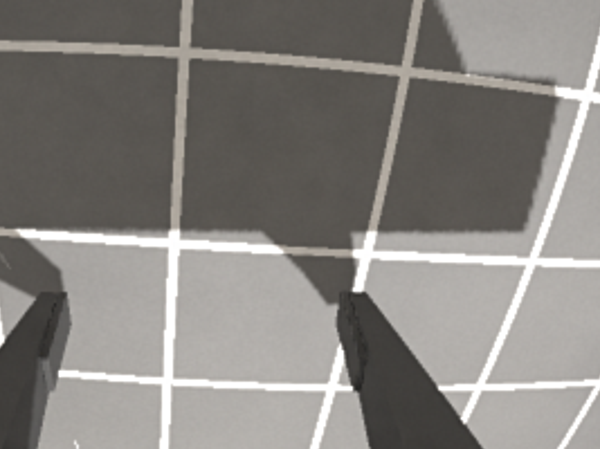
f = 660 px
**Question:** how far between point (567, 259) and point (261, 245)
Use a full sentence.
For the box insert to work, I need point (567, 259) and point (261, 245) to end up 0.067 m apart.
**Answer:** A string stretched from point (567, 259) to point (261, 245) would measure 0.054 m.

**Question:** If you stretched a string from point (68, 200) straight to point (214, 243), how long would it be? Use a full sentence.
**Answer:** As the crow flies, point (68, 200) to point (214, 243) is 0.023 m.

